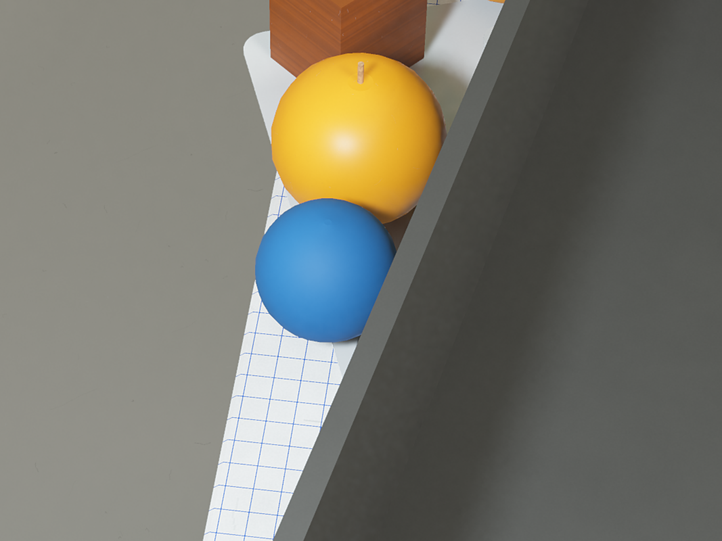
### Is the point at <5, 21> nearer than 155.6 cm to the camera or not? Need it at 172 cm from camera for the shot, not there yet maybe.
no

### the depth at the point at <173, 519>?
178.1 cm

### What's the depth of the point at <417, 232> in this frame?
74.6 cm

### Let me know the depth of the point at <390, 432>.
77 cm

